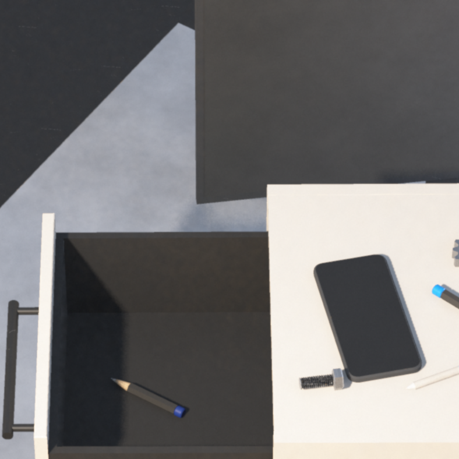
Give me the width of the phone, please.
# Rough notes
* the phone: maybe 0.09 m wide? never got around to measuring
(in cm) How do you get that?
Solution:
Distance ≈ 302.6 cm
Edge pixels: (331, 329), (402, 306)
Apparent size = √((402 − 331)² + (329 − 306)²) = 75 px
Focal length ≈ 3190 px
Physical size = distance × apparent size / focal length = 302.6 × 75 / 3190 = 7.1 cm
